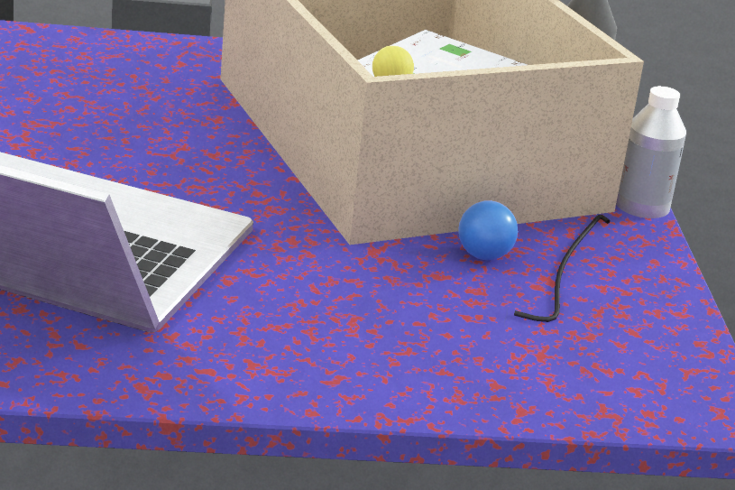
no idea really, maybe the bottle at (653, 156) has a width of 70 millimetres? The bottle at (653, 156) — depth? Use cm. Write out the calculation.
True size ≈ 5.4 cm
Edge pixels: (628, 147), (680, 157)
Apparent size = √((680 - 628)² + (157 - 147)²) = 53 px
Focal length ≈ 1480 px
Distance = focal length × true size / apparent size = 1480 × 5.4 / 53 = 150.8 cm
